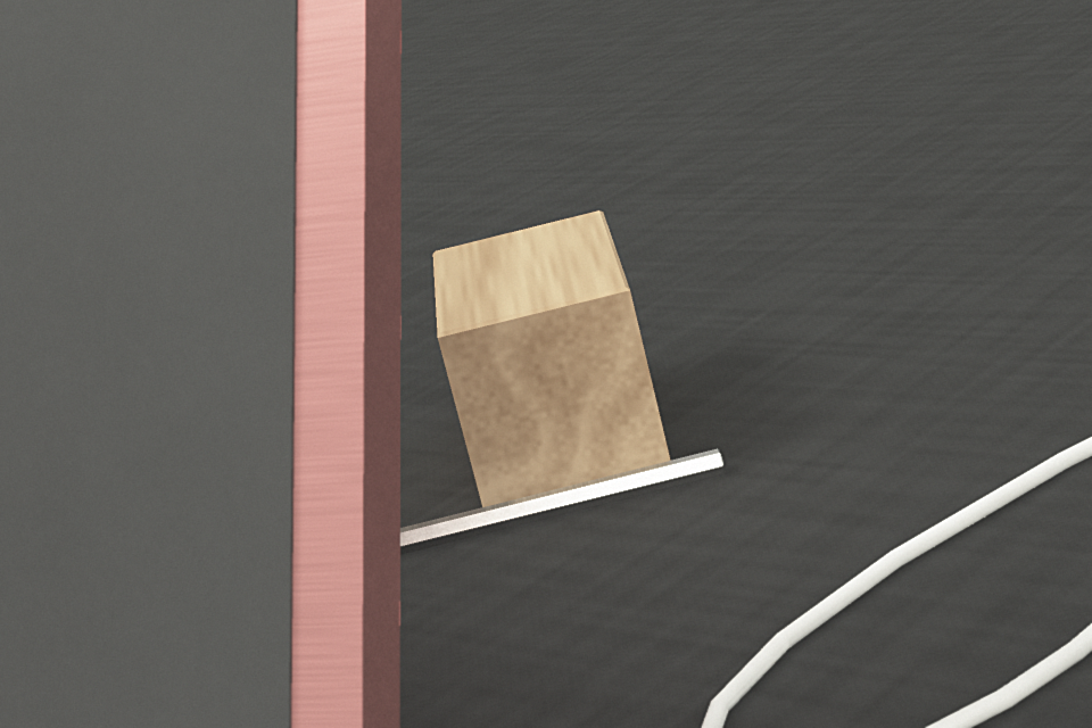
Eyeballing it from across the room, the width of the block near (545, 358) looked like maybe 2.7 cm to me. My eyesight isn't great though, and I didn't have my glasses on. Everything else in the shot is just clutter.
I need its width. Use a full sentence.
In reality, the block near (545, 358) is 3.9 cm wide.

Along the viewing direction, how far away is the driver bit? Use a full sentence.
The driver bit sits 47.1 cm from the camera.

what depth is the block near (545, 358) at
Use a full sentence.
Relative to the camera, the block near (545, 358) sits at a depth of 46.8 cm.

